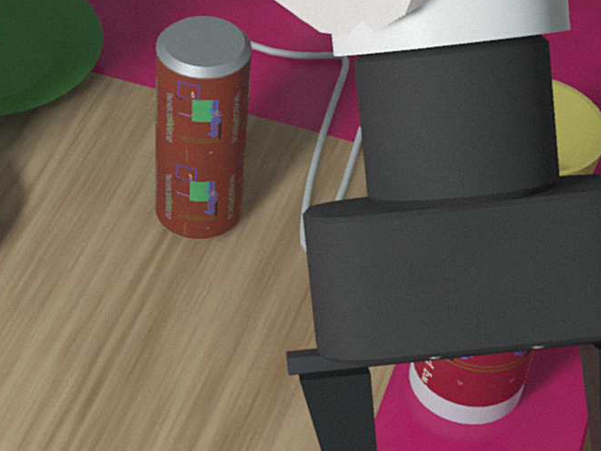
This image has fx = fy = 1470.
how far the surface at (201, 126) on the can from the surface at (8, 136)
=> 18.1 cm.
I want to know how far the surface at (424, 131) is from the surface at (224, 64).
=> 33.9 cm.
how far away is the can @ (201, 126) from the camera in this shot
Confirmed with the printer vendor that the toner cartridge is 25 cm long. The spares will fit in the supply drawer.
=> 82.2 cm.
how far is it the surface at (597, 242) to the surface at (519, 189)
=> 3.1 cm.
